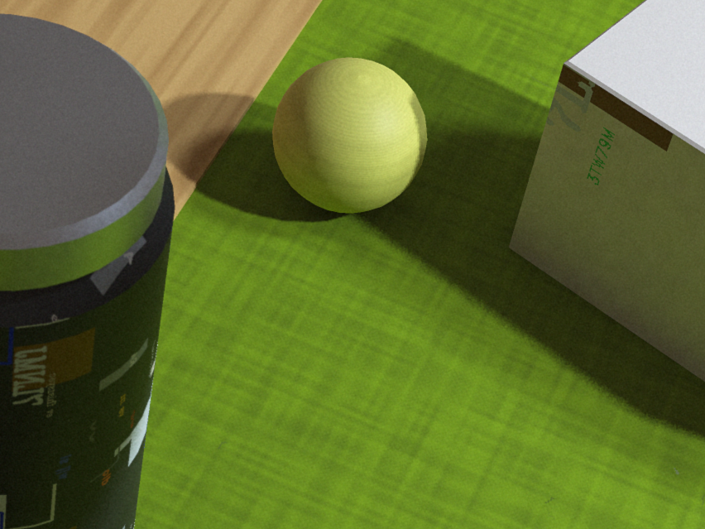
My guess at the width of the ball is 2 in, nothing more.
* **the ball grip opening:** 1.6 in
